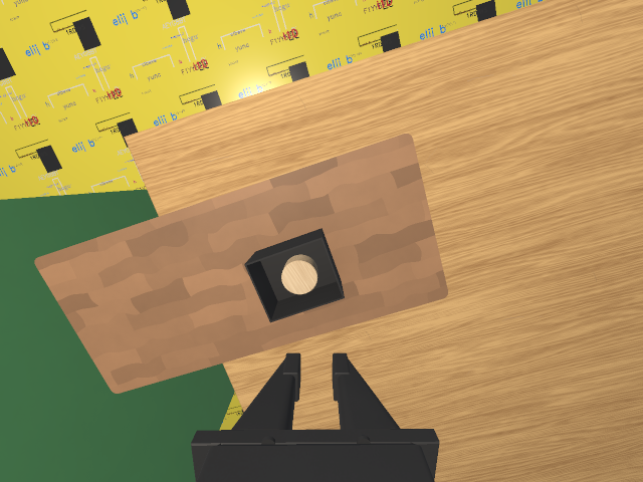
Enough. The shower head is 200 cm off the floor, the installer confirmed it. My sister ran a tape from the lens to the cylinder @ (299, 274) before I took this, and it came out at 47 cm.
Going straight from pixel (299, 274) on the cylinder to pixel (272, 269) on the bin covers 6.6 cm.
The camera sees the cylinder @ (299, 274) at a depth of 47 cm.
